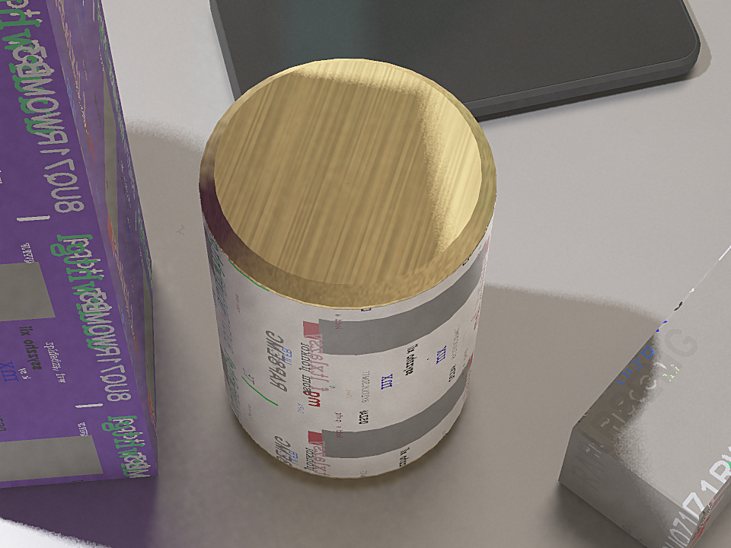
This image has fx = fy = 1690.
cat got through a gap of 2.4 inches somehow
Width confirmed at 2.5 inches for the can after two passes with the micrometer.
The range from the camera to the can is 14 inches.
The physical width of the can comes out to 2.5 inches.
